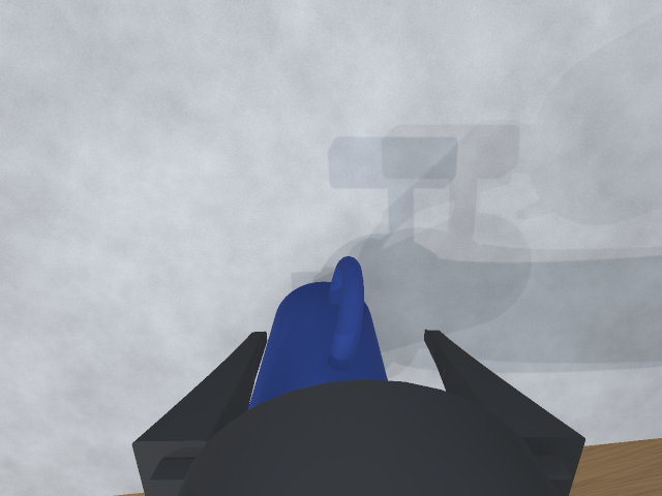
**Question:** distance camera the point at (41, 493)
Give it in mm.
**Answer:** 277

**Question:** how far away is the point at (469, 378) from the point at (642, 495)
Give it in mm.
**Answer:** 352

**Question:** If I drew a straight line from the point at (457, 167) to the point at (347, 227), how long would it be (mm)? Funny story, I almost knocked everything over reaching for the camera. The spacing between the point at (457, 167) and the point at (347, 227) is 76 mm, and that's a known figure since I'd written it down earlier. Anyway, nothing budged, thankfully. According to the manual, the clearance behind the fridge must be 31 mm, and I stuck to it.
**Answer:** 76

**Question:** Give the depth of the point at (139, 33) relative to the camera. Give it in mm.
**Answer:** 172

